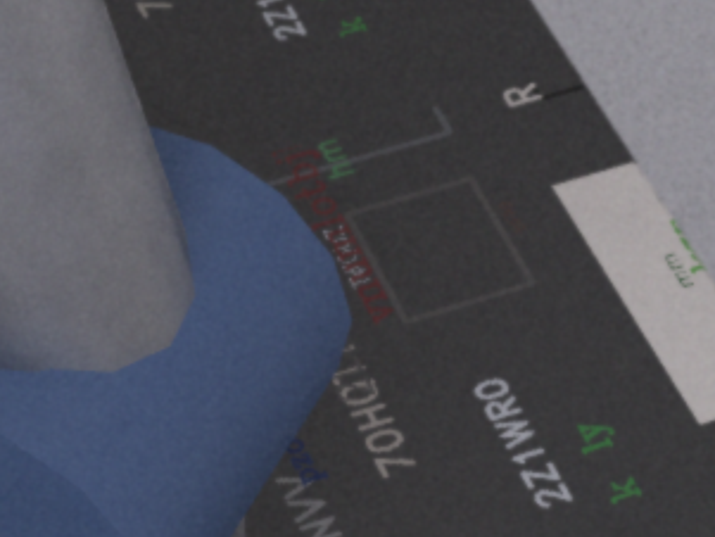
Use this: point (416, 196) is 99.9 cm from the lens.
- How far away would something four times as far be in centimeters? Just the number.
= 399.6
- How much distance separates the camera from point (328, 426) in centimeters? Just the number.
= 93.5
